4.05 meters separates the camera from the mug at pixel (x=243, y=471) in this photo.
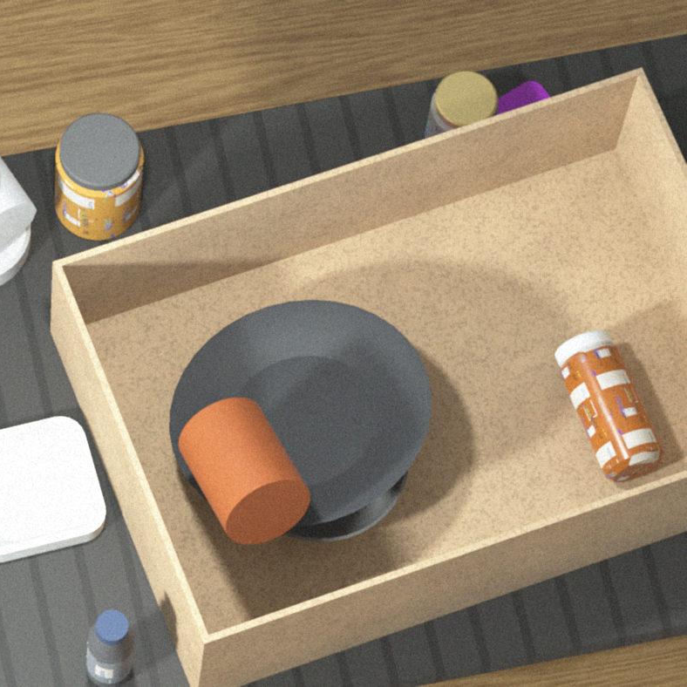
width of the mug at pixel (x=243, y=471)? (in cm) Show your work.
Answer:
Depth ≈ 405.0 cm (your figure)
Opposite edges: (204, 494), (282, 448)
Apparent size = √((282 - 204)² + (494 - 448)²) = 91 px
Focal length ≈ 4430 px
Real size = depth · apparent size / focal length = 405.0 · 91 / 4430 = 8.3 cm
